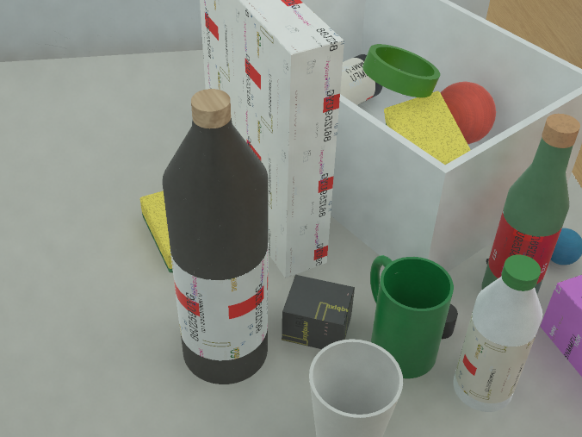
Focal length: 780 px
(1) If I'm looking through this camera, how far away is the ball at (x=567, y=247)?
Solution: About 34.5 inches
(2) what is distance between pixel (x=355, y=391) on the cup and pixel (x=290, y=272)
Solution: About 7.6 inches
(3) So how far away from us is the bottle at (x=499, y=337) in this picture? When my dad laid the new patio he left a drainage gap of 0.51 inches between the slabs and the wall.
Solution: About 26.9 inches
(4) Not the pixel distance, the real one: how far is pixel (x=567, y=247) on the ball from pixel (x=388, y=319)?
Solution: About 10.4 inches
